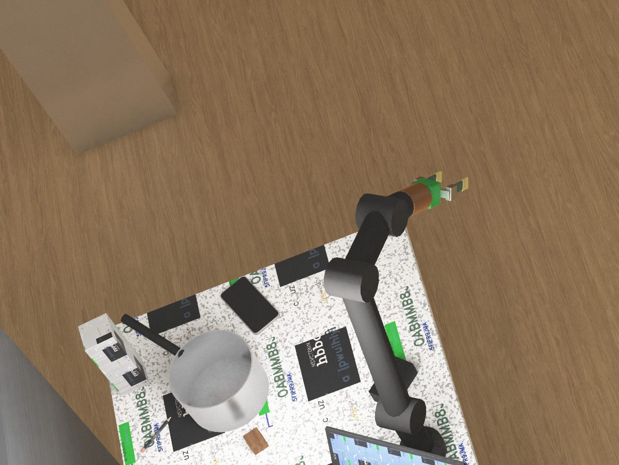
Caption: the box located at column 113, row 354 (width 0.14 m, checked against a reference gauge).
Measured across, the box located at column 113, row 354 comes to 0.14 m.
